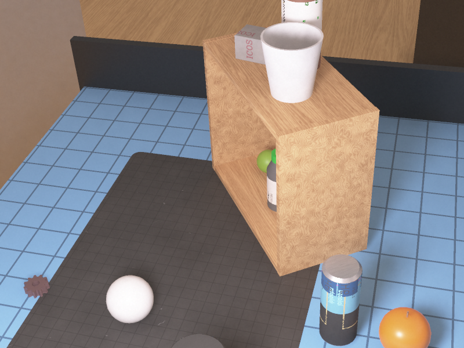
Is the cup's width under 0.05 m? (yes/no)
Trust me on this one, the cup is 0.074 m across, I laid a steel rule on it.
no

